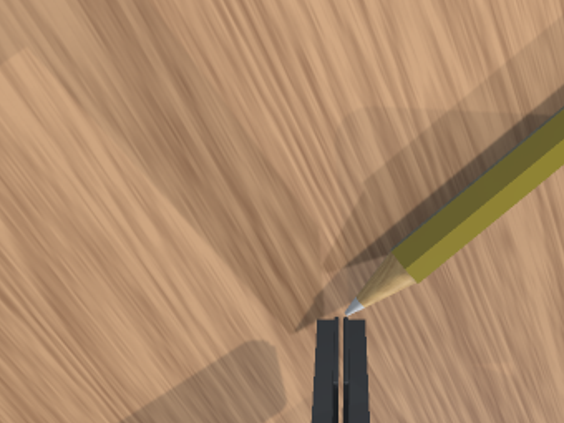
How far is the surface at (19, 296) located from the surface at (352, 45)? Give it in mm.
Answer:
It comes to 75mm.
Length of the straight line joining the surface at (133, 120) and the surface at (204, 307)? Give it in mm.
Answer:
I get 41mm.
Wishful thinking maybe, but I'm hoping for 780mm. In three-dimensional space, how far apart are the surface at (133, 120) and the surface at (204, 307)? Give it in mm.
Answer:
Roughly 41mm in a straight line.
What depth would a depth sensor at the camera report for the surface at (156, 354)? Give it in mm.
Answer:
133mm or so.
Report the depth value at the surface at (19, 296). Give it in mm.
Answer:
About 122mm.
